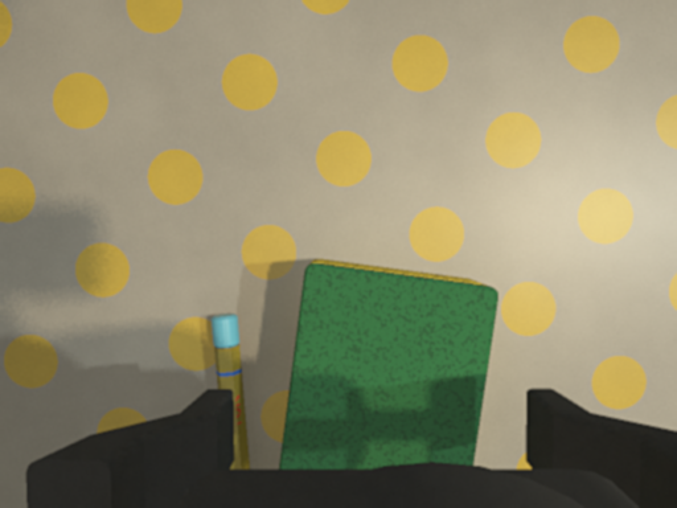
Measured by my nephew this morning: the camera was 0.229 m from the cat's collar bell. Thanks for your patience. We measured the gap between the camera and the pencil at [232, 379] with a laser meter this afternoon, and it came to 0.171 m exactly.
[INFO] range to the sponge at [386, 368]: 0.15 m
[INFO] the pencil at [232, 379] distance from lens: 0.171 m
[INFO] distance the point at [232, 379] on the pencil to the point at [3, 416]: 0.087 m
